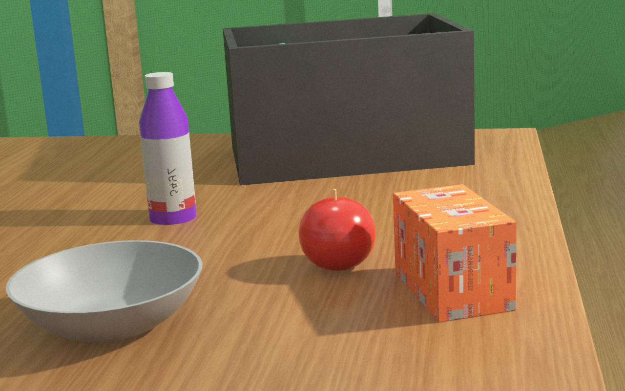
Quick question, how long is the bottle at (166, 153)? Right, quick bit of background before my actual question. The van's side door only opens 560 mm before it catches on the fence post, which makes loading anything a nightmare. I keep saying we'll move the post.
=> approximately 168 mm
